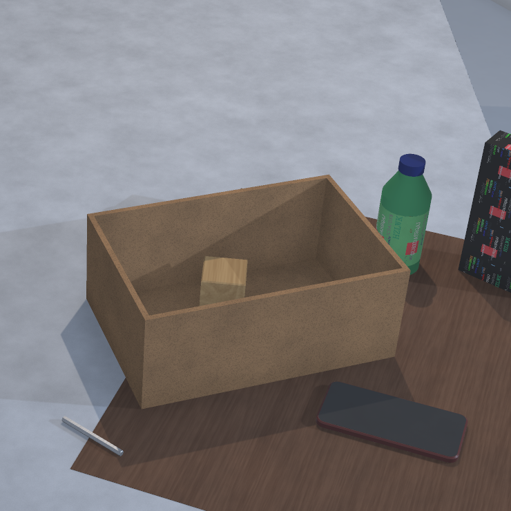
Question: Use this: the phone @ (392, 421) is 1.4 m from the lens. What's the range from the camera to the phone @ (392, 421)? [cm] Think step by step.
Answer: Depth = 140.0 cm (from the question)
So the depth is 140.0 cm.
